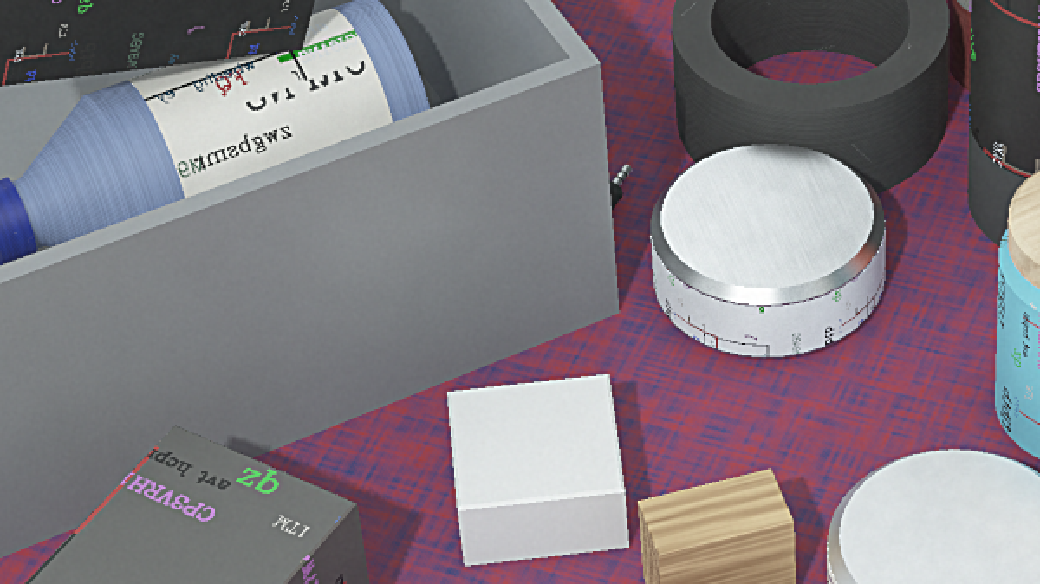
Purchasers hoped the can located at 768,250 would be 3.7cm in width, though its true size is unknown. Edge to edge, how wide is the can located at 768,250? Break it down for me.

Depth ≈ 122.3 cm
Edges: (652, 251), (884, 251)
Span in the image = 884 - 652 = 232 px
Focal length ≈ 3410 px
Actual span = depth × span in the image / focal length = 122.3 × 232 / 3410 = 8.3 cm
